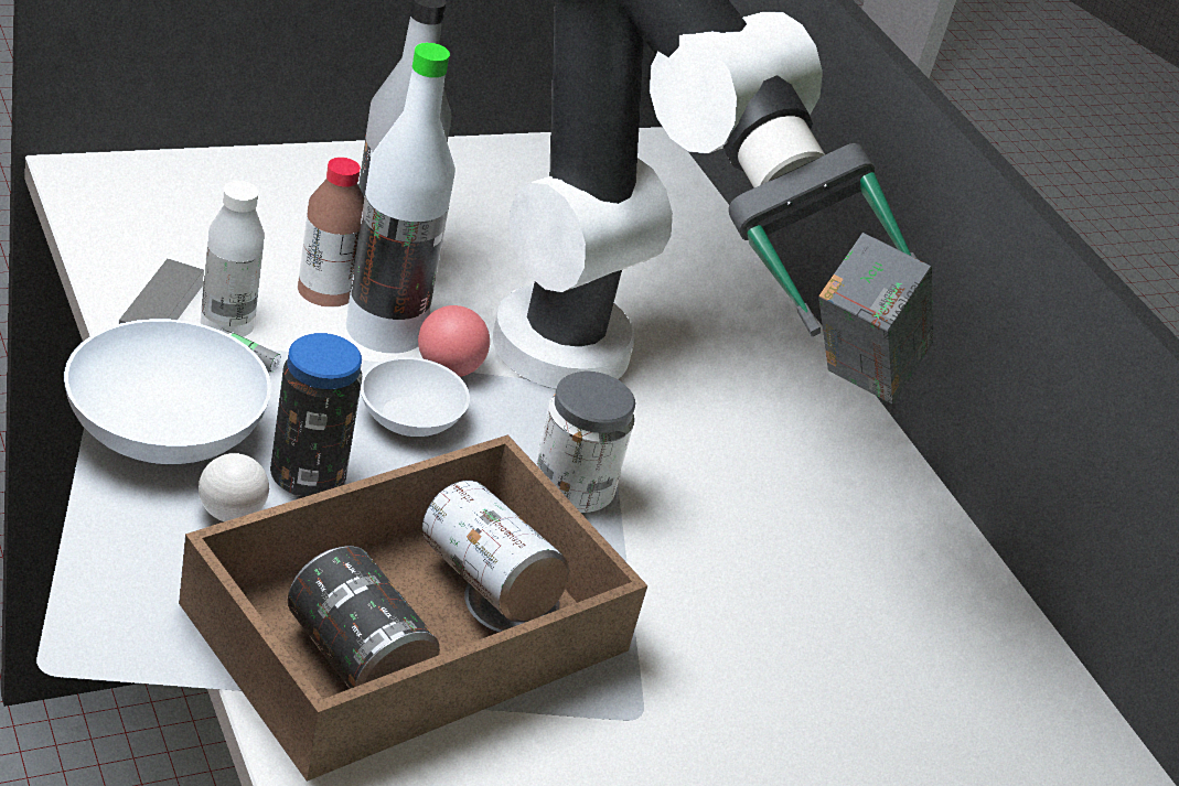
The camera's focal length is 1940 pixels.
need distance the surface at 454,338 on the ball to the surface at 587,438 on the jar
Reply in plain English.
Around 0.6 ft, point to point.
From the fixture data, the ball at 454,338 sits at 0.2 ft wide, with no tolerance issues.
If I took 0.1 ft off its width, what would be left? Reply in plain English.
That would be 0.1 ft.
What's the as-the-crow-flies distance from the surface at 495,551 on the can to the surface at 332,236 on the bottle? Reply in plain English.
1.4 ft
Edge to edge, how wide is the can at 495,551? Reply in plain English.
0.2 ft wide.
